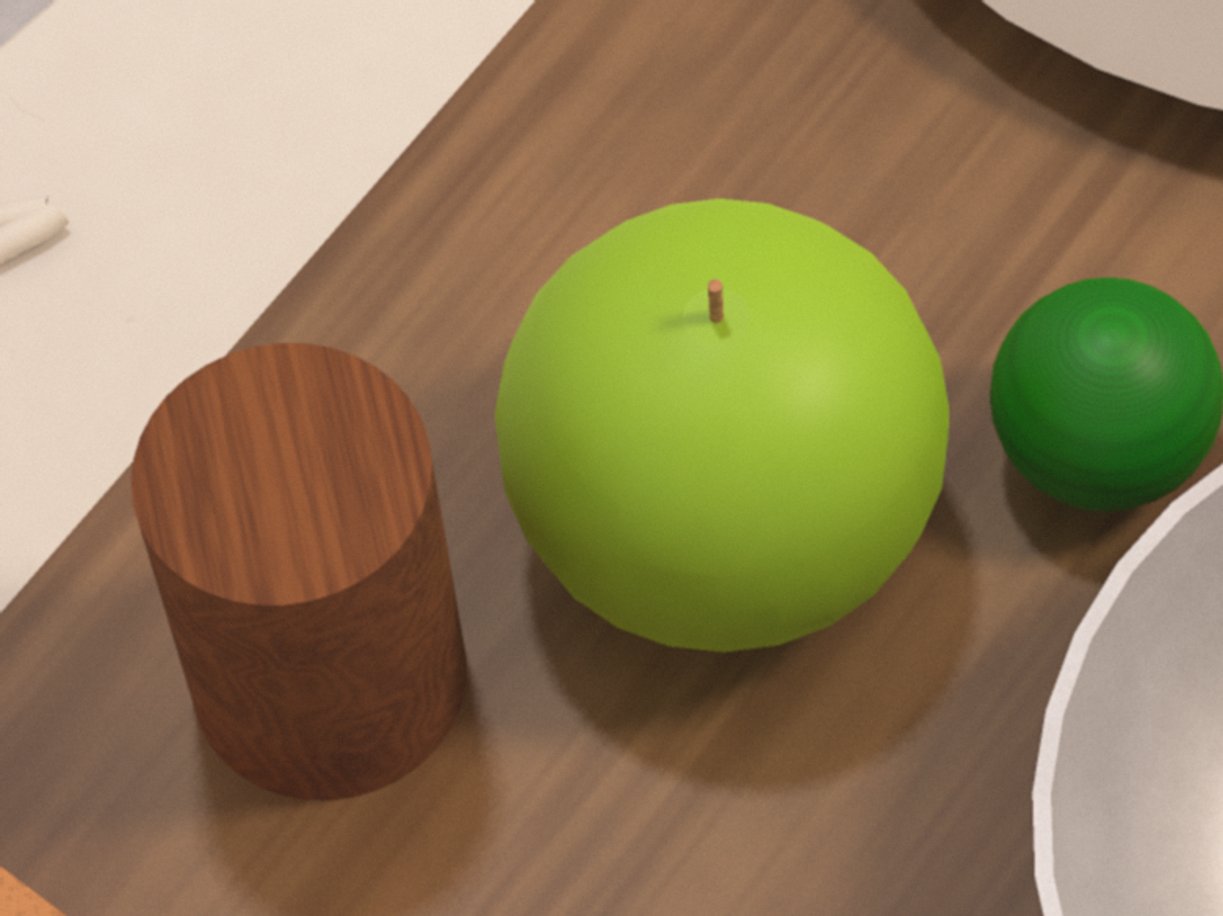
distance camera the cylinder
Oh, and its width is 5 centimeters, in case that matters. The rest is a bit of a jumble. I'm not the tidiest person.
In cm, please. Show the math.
True span = 5.0 cm (your figure)
Opposite edges: (167, 613), (444, 529)
Apparent span = √((444 − 167)² + (613 − 529)²) = 289 px
Focal length ≈ 4340 px
Distance = focal length × true span ÷ apparent span = 4340 × 5.0 ÷ 289 = 75.1 cm
